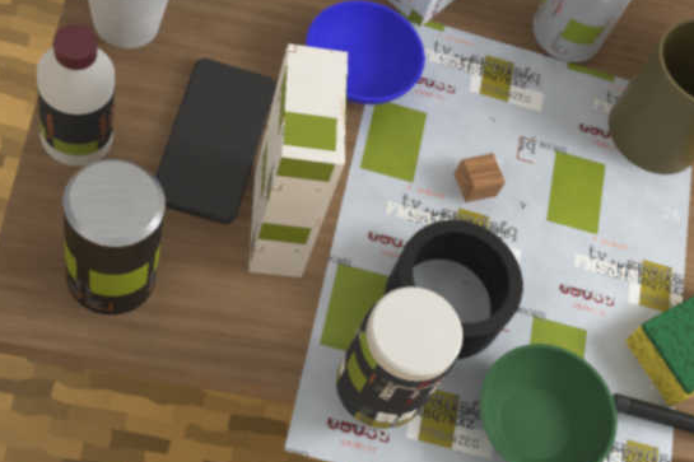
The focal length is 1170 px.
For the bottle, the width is 5 cm.
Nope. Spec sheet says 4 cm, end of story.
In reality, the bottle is 4 cm wide.
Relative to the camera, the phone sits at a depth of 71 cm.
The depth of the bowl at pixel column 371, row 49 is 77 cm.
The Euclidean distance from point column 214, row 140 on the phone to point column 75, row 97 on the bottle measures 10 cm.
